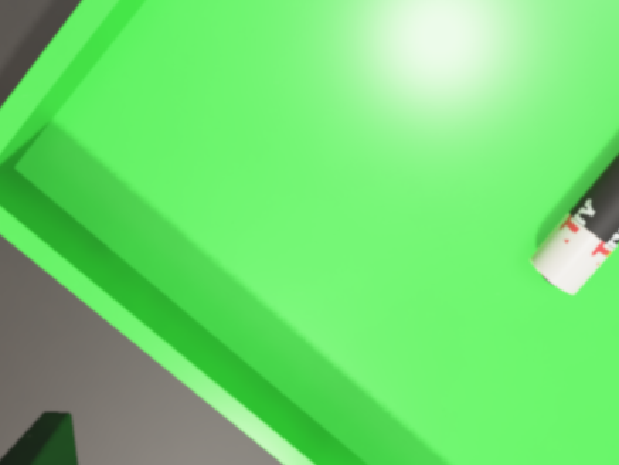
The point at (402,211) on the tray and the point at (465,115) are 1.1 inches apart.
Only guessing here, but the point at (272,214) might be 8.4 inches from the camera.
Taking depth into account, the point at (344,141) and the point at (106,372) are 3.9 inches apart.
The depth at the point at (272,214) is 7.8 inches.
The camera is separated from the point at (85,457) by 9.1 inches.
